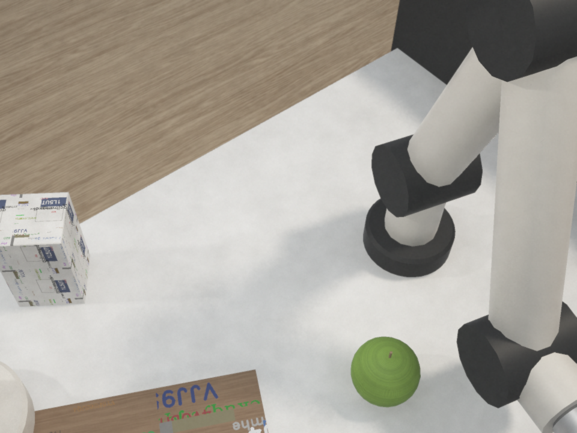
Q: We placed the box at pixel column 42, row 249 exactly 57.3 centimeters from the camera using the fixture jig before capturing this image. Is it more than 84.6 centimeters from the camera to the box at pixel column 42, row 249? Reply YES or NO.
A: NO.
